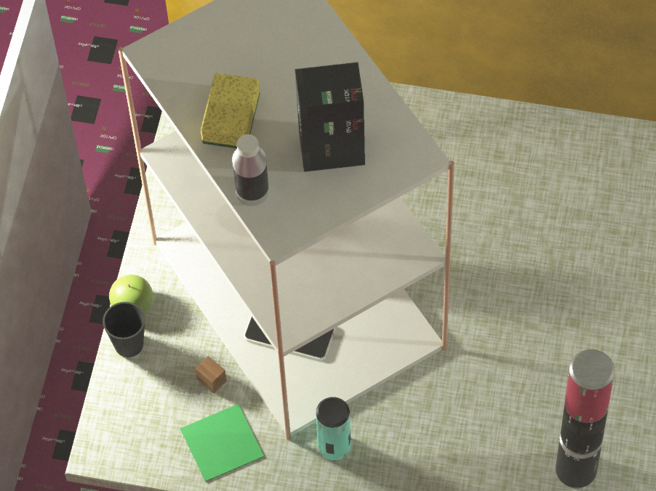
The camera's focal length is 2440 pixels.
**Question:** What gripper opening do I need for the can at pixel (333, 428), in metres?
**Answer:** 0.05 metres.

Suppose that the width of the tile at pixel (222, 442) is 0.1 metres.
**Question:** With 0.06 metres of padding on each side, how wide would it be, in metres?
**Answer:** 0.22 metres.

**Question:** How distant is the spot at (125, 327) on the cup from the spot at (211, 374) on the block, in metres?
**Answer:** 0.17 metres.

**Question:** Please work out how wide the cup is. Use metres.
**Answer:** 0.07 metres.

